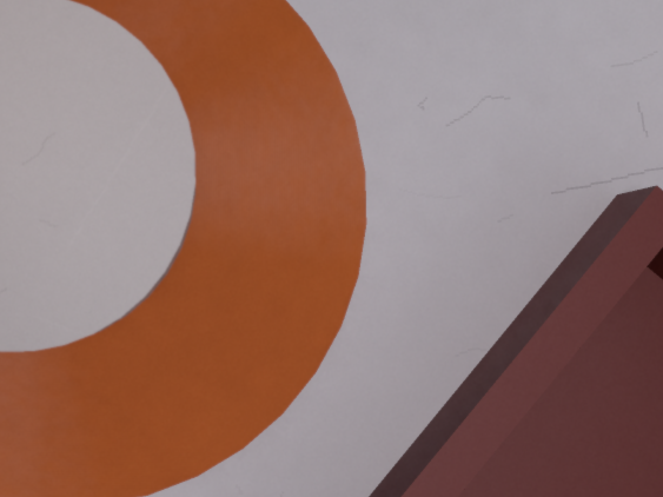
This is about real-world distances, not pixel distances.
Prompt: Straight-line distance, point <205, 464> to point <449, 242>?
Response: ~14.1 centimetres

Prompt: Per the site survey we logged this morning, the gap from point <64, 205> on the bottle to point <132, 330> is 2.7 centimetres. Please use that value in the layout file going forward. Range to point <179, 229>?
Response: ~14.8 centimetres

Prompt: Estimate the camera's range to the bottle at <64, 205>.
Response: ~14.8 centimetres

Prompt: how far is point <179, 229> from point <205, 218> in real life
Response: ~2.4 centimetres

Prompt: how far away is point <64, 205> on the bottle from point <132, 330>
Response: 2.7 centimetres

